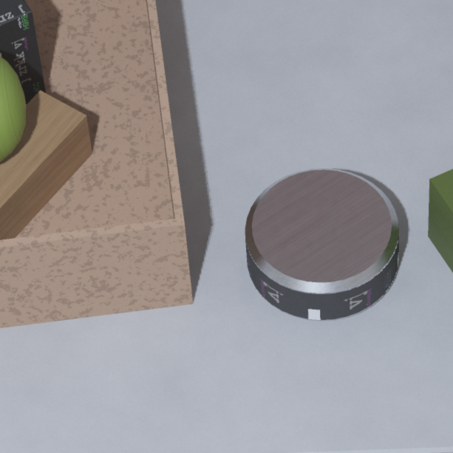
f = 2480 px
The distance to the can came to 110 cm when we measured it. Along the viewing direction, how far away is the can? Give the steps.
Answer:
Distance = 110.0 cm (as stated)
There's nothing to calculate: the depth is 110.0 cm.
